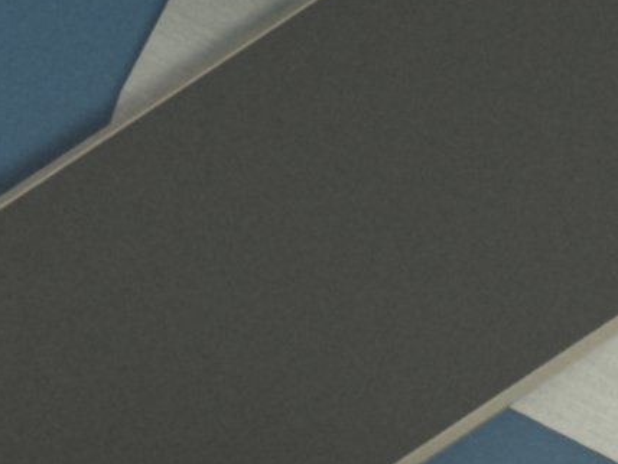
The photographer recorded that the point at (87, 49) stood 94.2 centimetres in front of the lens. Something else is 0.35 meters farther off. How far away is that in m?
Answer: 1.292 meters
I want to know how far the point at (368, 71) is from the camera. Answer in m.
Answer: ~0.929 meters
